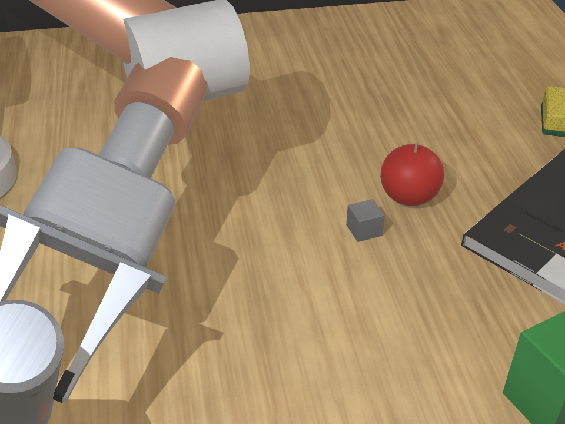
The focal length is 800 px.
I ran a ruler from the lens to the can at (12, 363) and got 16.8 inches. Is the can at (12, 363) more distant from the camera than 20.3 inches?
no
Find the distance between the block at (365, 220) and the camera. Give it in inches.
29.1 inches
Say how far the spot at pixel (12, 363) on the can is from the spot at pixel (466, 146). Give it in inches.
23 inches
